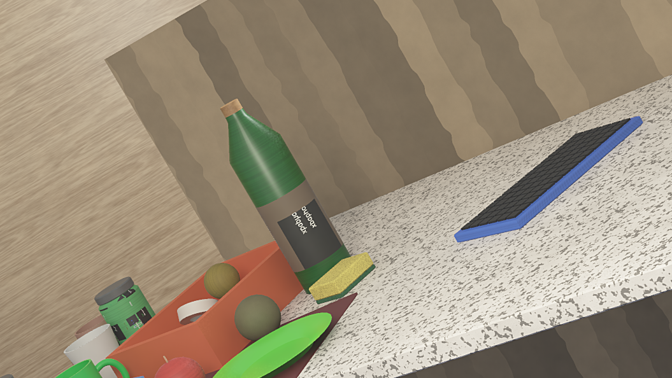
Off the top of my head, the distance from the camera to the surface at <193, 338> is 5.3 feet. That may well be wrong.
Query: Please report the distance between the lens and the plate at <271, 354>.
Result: Depth: 6 feet.
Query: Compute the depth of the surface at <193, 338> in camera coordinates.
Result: Around 6.3 feet.
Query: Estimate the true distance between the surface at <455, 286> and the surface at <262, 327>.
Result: Close to 1.1 feet.
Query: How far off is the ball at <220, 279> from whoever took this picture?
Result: I'd say 6.9 feet.
